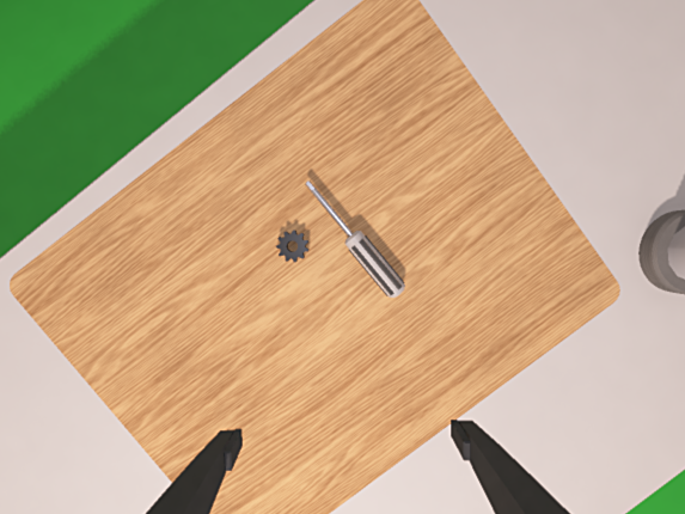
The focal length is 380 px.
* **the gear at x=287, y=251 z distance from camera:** 396 millimetres
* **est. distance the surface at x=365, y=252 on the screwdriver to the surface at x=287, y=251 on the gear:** 80 millimetres
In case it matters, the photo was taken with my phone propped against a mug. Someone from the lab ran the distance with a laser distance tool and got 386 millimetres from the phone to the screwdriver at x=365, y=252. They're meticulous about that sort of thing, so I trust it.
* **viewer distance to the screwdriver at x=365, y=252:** 386 millimetres
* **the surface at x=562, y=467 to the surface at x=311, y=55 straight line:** 526 millimetres
